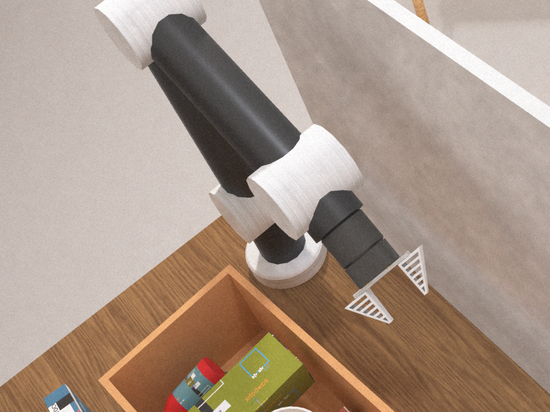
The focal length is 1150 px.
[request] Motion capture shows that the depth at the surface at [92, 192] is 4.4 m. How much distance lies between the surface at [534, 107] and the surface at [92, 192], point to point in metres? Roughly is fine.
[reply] roughly 3 m
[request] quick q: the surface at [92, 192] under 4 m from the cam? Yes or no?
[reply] no
